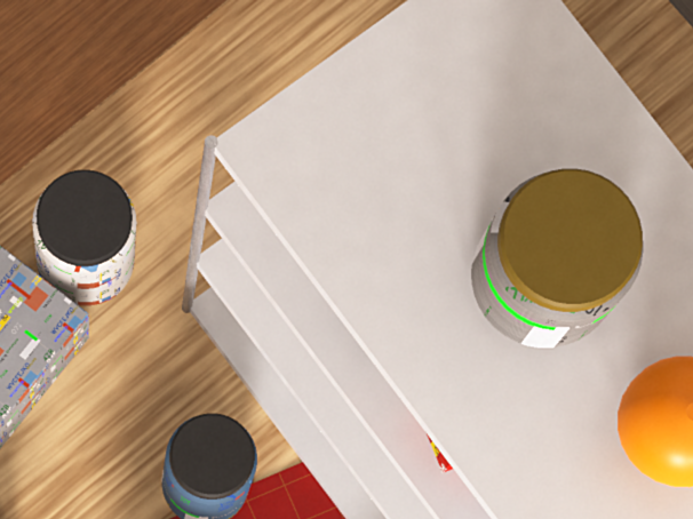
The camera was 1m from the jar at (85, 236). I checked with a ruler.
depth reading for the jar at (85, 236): 1m.
